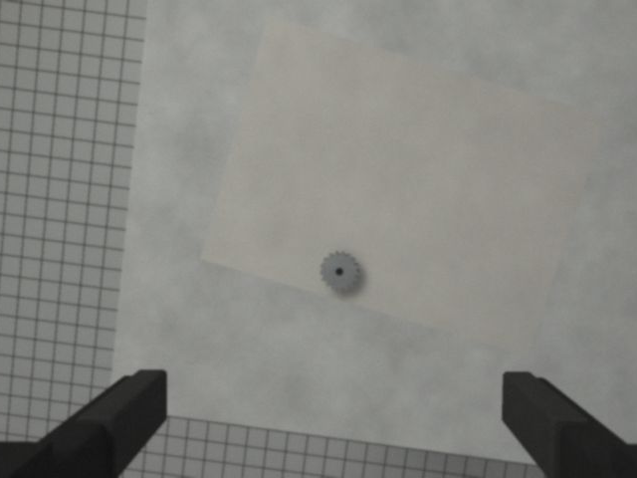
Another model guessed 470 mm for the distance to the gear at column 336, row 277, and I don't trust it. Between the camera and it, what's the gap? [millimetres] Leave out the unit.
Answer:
446
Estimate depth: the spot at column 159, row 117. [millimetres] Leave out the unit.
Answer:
460
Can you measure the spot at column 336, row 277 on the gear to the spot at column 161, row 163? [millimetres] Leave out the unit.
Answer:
186
